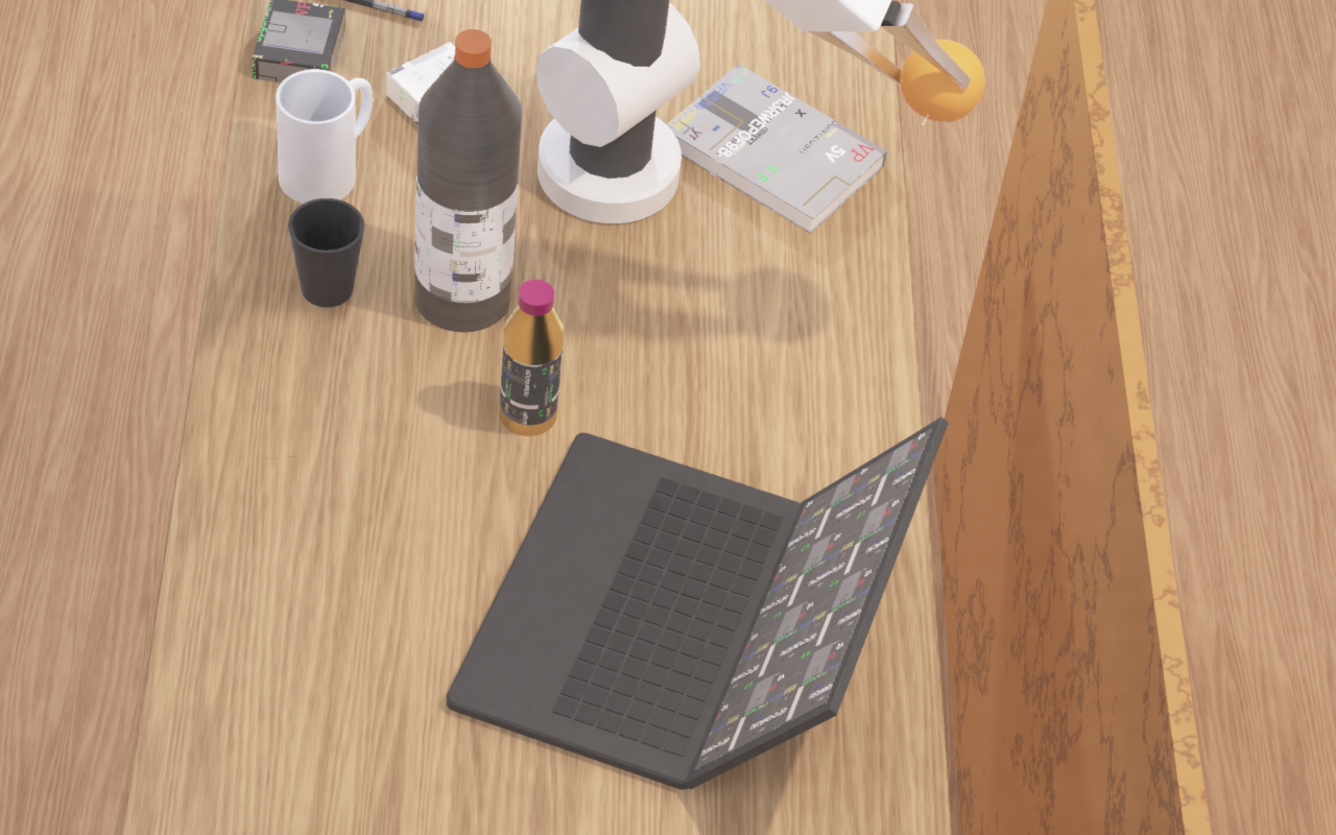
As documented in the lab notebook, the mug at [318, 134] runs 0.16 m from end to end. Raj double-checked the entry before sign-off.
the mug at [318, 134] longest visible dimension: 0.16 m
